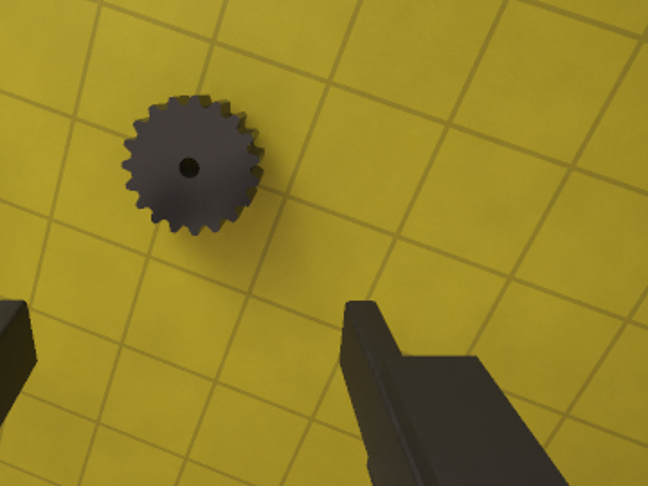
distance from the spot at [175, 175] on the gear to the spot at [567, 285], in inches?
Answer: 5.6 in
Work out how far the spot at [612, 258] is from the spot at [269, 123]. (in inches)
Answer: 5 in
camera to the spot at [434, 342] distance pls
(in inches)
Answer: 7.7 in
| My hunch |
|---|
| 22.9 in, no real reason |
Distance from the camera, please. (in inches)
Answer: 7.7 in
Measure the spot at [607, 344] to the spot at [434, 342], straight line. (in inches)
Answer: 2.3 in
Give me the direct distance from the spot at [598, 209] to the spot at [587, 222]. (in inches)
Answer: 0.2 in
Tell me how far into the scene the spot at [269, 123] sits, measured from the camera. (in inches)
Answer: 6.5 in
